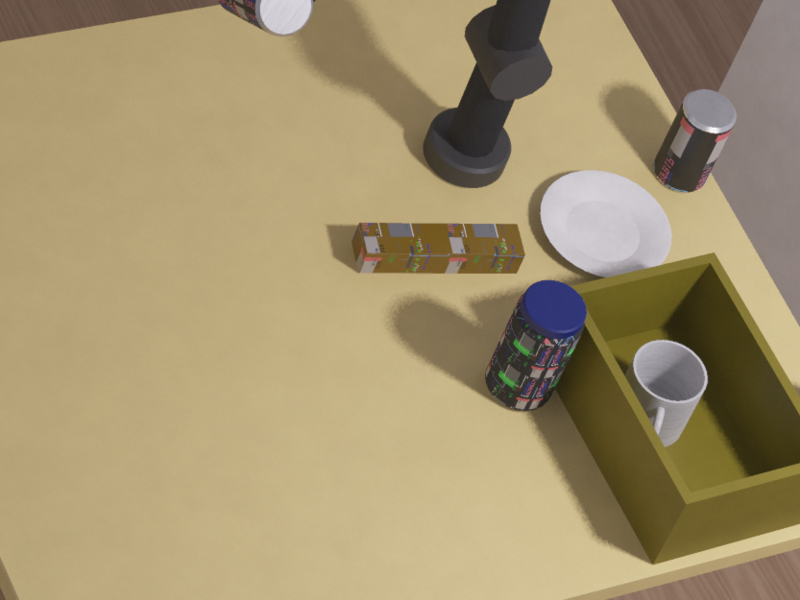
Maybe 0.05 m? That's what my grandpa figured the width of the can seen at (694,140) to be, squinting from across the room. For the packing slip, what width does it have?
The width across the can seen at (694,140) works out to 0.07 m.
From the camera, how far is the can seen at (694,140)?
In camera coordinates, the can seen at (694,140) has a depth of 4.7 m.
